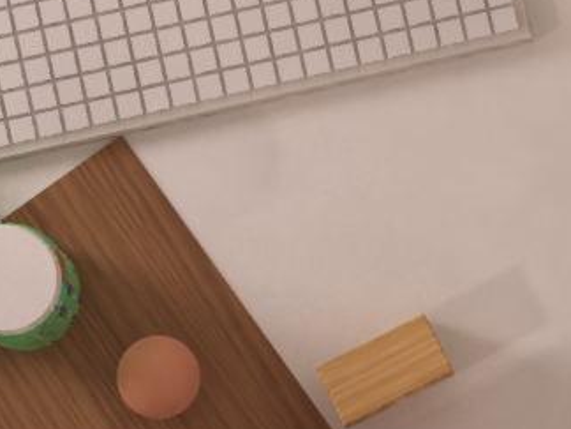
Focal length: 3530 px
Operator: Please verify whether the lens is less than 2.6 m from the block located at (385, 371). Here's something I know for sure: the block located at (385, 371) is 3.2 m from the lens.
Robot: Nope.
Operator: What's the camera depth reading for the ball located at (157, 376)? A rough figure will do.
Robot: About 3.2 m.
